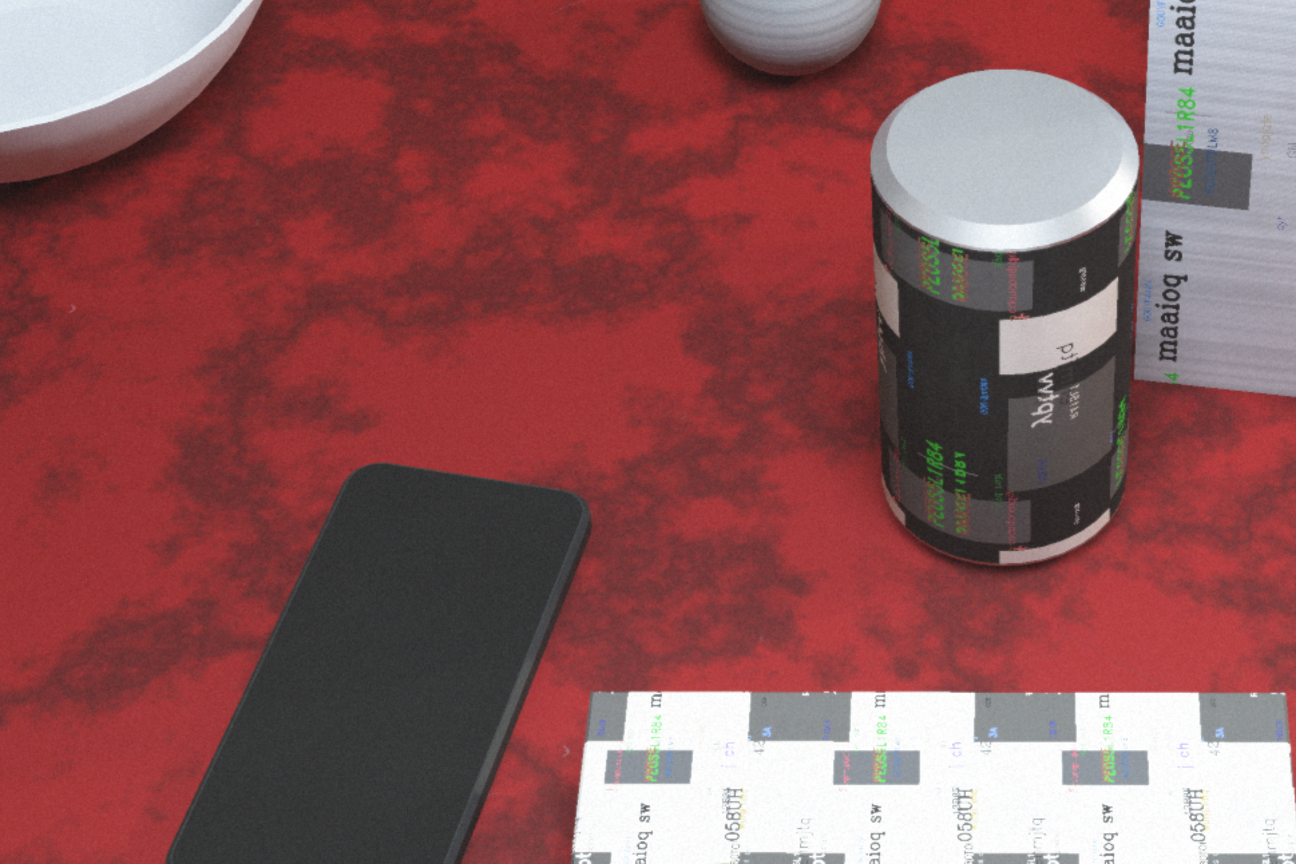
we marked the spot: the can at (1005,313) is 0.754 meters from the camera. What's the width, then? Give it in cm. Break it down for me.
Depth = 75.4 cm (as stated)
Opposite edges: (876, 317), (1132, 317)
Size in pixels = 1132 - 876 = 256 px
Focal length: about 3180 px
Physical size = depth * size in pixels / focal length = 75.4 * 256 / 3180 = 6.1 cm
